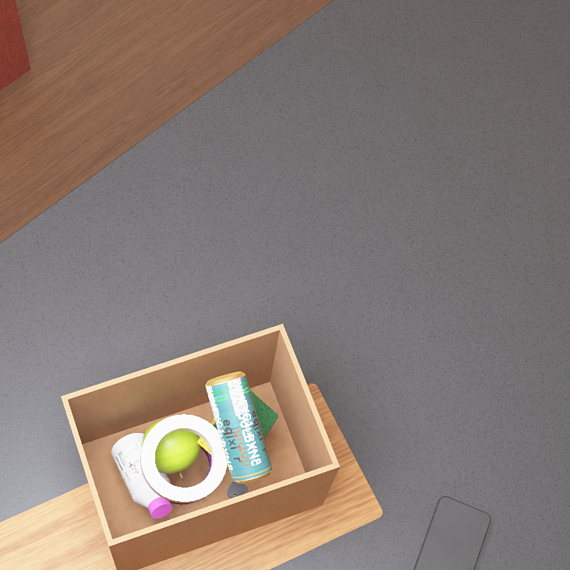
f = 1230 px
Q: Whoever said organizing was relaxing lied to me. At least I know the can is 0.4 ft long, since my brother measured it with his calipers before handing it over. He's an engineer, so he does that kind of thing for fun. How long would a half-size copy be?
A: 0.2 ft.
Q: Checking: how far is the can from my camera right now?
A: 4.5 ft.
